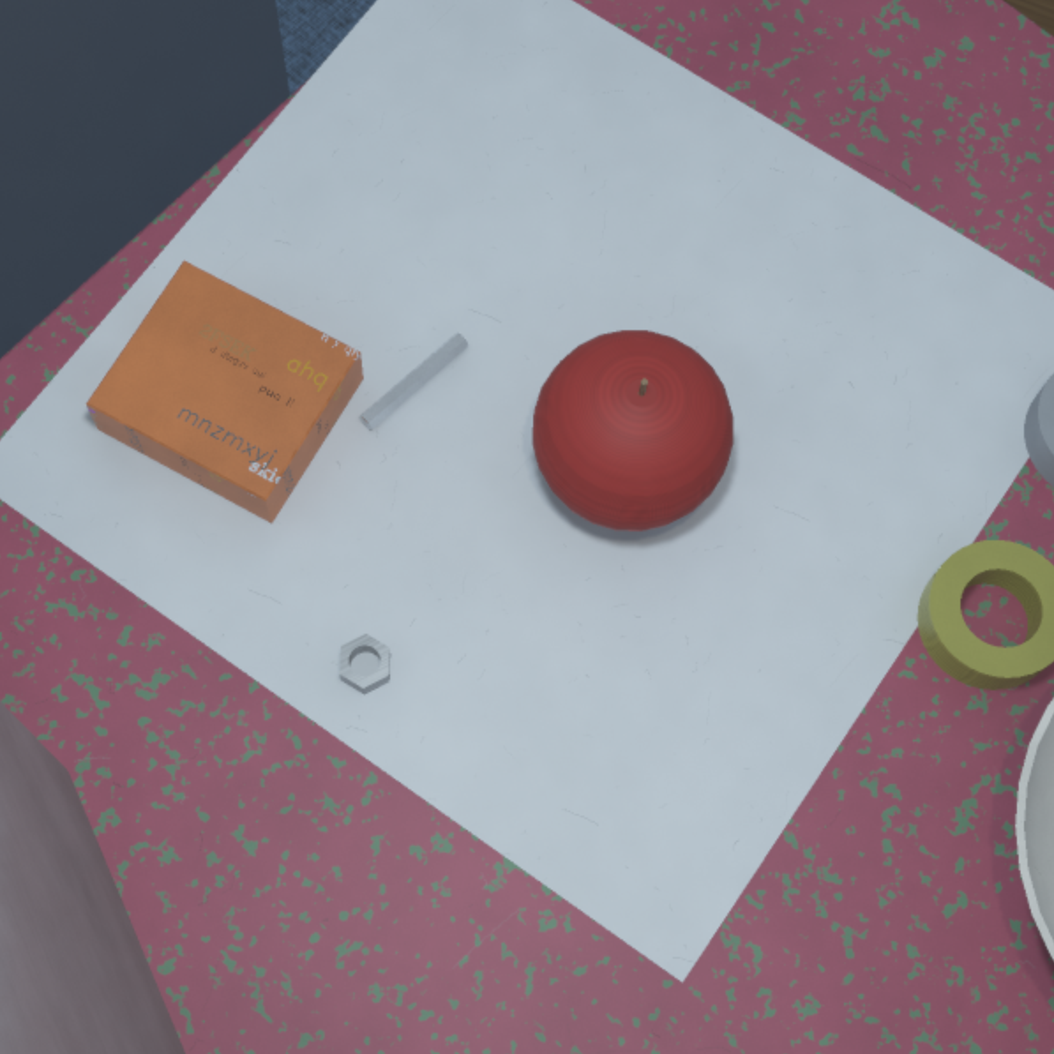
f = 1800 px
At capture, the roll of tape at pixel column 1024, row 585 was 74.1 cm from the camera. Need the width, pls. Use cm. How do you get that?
Distance ≈ 74.1 cm, as given
Edge pixels: (942, 668), (1048, 562)
Size in the image = √((1048 - 942)² + (668 - 562)²) = 150 px
Actual size = distance × size in the image / focal length = 74.1 × 150 / 1800 = 6.2 cm
